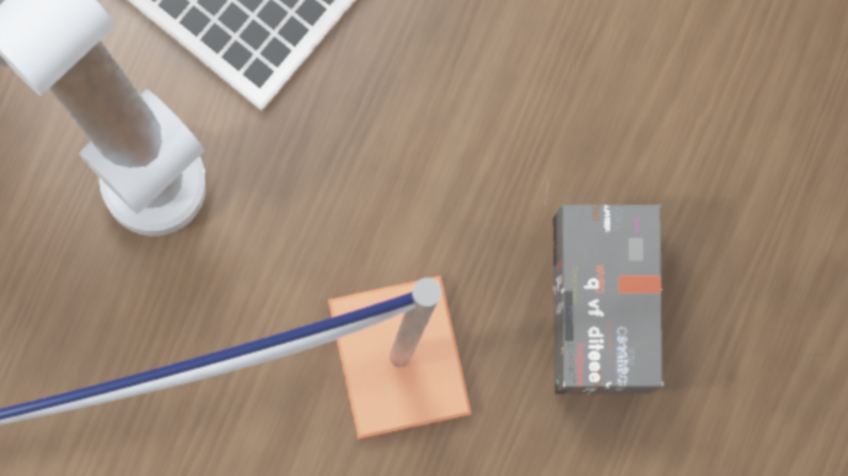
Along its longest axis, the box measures 0.13 meters.
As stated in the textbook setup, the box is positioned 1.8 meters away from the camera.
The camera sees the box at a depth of 1.8 meters.
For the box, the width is 0.07 meters.
